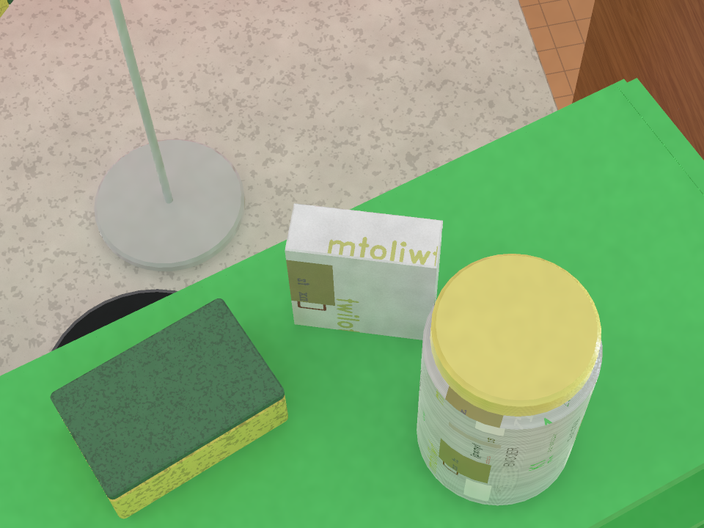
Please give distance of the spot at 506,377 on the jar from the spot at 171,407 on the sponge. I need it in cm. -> Around 18.4 cm
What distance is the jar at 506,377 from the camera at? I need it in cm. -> Around 55 cm
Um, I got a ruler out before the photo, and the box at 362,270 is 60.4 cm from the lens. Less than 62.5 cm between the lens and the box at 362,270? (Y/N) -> Y
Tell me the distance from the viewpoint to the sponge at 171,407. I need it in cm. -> Around 60.9 cm
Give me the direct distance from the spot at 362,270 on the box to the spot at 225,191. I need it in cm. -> Around 65.7 cm
